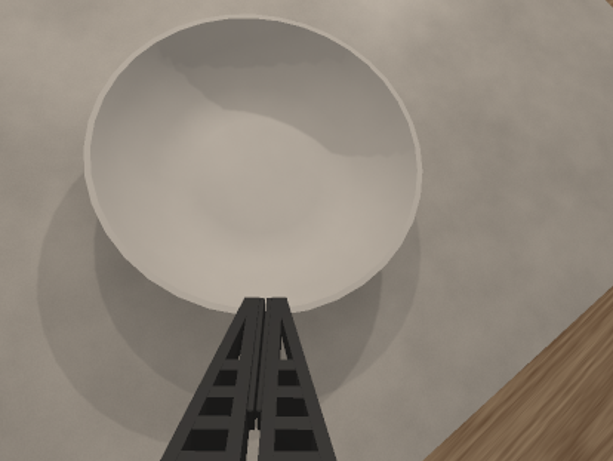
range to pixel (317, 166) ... 27.5 centimetres
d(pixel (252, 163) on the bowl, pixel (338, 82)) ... 7.3 centimetres
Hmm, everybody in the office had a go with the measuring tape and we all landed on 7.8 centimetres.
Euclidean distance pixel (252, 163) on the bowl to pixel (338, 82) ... 7.8 centimetres
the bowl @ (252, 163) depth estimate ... 28.6 centimetres
